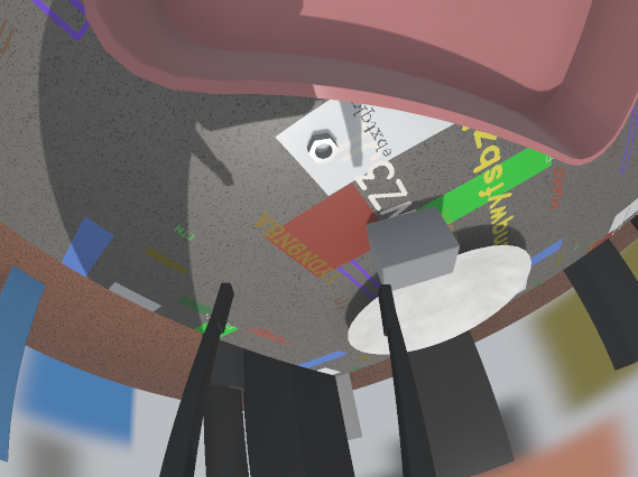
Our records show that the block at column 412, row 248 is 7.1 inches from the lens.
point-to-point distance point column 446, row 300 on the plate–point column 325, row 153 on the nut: 10.1 inches.
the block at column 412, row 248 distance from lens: 7.1 inches.
